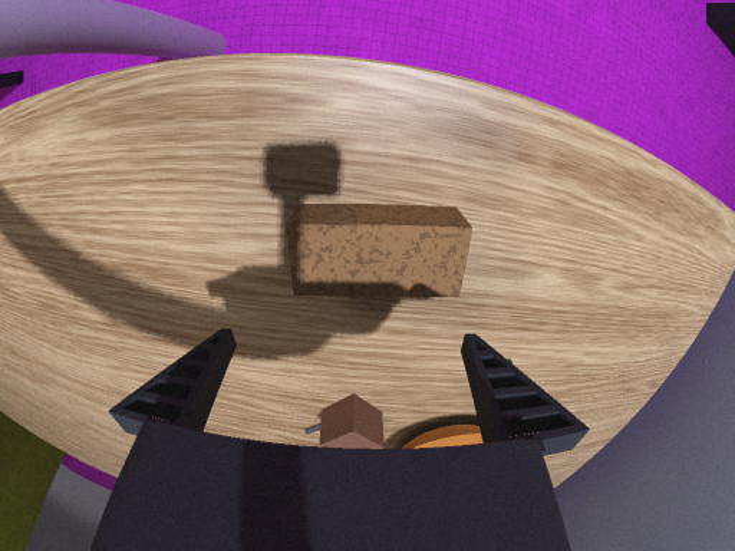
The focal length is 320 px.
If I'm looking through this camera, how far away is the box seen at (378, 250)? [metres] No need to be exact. 0.18
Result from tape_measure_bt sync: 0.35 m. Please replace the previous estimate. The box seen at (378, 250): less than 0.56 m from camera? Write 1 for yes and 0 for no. 1
